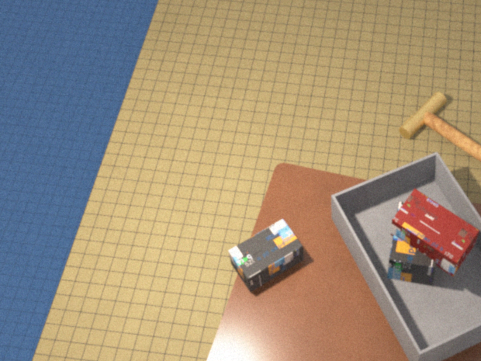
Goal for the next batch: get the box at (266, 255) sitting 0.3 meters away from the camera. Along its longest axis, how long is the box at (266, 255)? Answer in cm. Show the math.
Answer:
Depth: about 138.9 cm
Edges: (237, 272), (295, 237)
Apparent size = sqrt((295 - 237)^2 + (272 - 237)^2) = 68 px
Focal length: about 860 px
Real size = depth * apparent size / focal length = 138.9 * 68 / 860 = 11.0 cm
